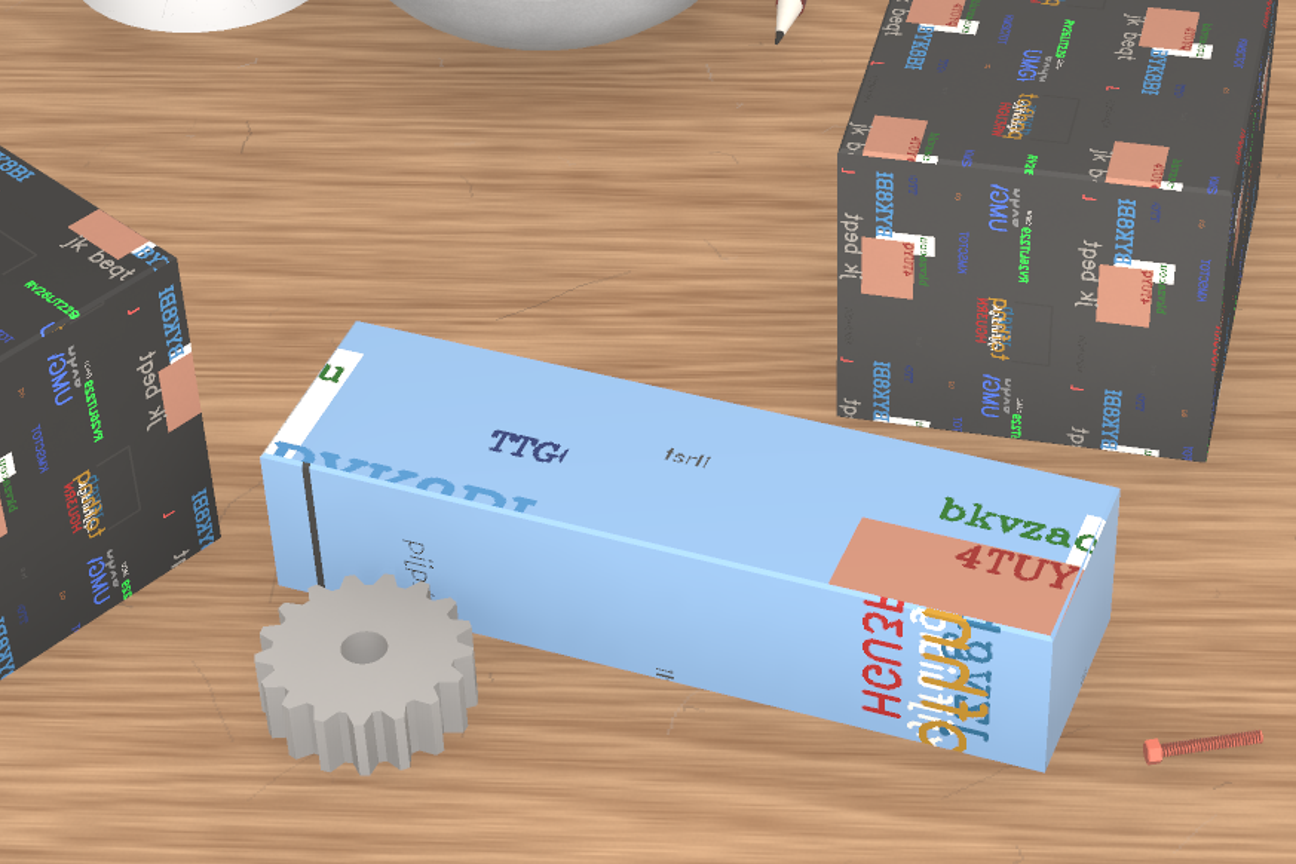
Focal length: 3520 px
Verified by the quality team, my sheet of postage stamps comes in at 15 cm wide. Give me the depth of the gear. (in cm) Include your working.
Real span ~ 4.5 cm
Opposite edges: (260, 689), (474, 658)
Span in pixels = sqrt((474 - 260)**2 + (689 - 658)**2) = 216 px
Distance = focal length * real span / span in pixels = 3520 * 4.5 / 216 = 73.3 cm
